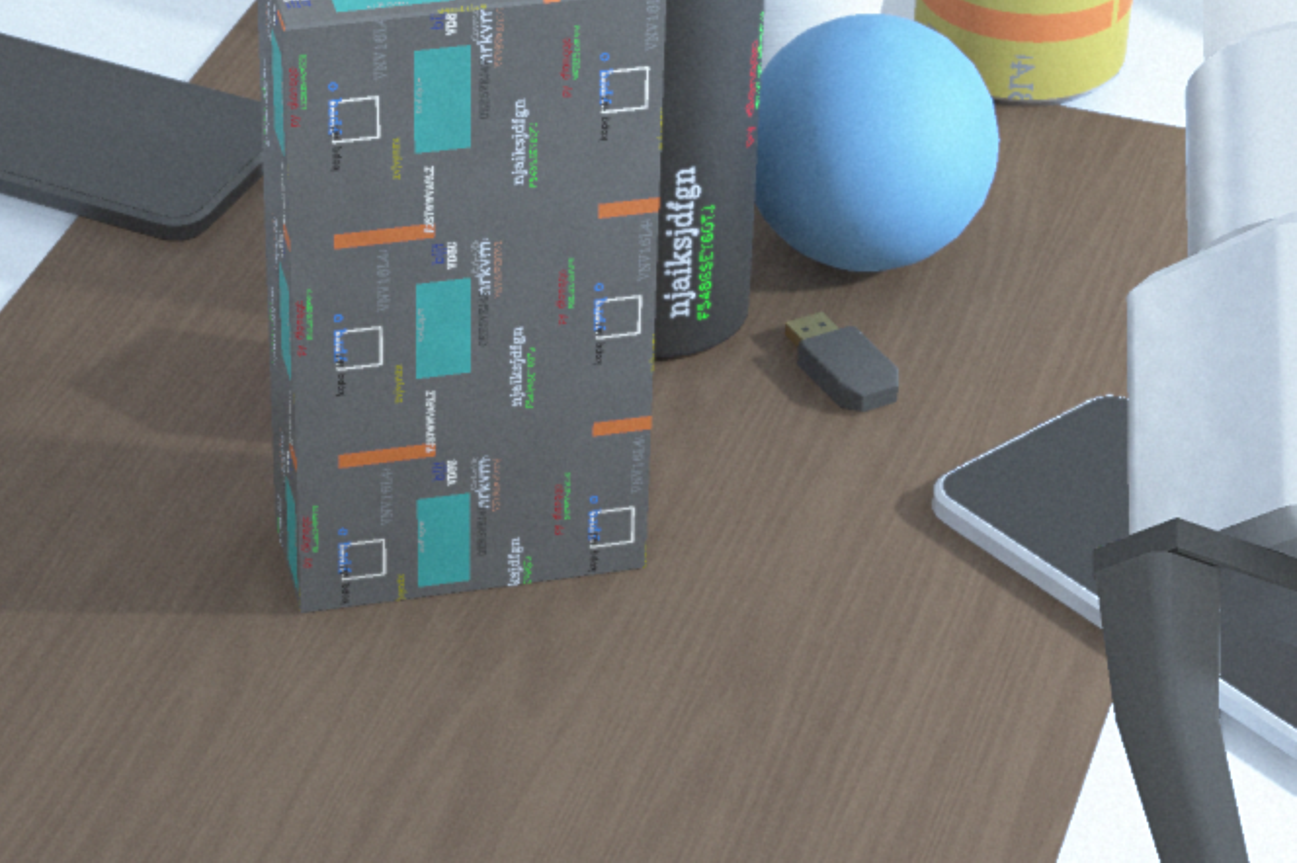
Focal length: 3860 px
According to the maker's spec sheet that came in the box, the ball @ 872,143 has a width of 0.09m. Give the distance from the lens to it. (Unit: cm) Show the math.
Actual span ≈ 9.0 cm (given)
Edge pixels: (757, 136), (997, 149)
Span in the image = √((997 − 757)² + (149 − 136)²) = 240 px
Depth = focal length × actual span ÷ span in the image = 3860 × 9.0 ÷ 240 = 144.8 cm
